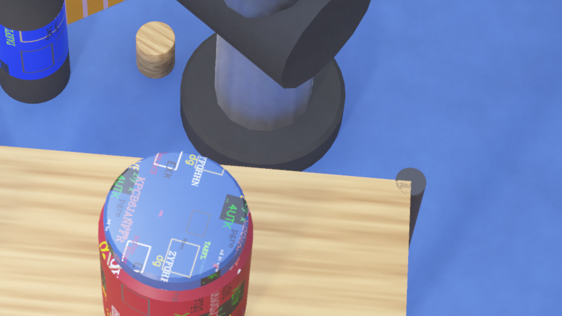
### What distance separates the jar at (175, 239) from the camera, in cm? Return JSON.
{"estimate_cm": 101.8}

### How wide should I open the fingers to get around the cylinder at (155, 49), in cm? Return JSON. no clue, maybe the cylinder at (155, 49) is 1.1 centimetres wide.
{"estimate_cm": 3.1}

